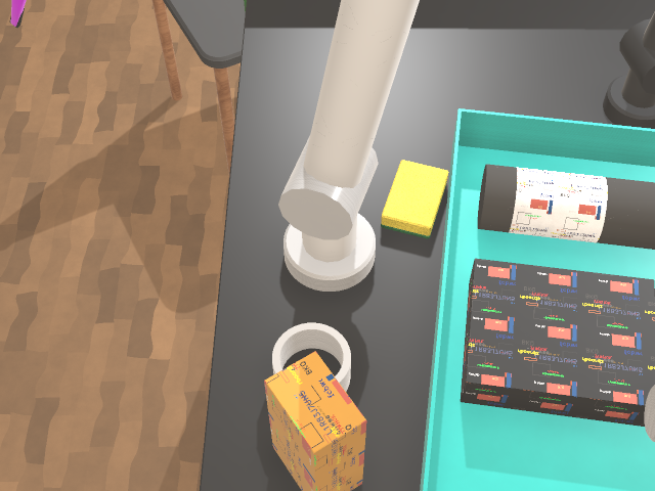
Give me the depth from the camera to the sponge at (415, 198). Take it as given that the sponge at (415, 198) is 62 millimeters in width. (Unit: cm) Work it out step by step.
True size = 6.2 cm (given)
Opposite edges: (390, 191), (439, 206)
Apparent size = √((439 - 390)² + (206 - 191)²) = 51 px
Focal length ≈ 910 px
Distance = focal length · true size / apparent size = 910 · 6.2 / 51 = 110.6 cm
